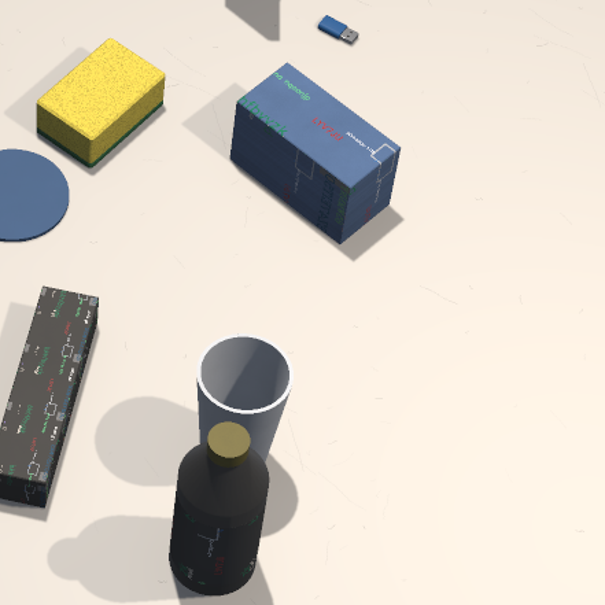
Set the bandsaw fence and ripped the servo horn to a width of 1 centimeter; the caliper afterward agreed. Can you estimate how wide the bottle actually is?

Around 6 centimeters

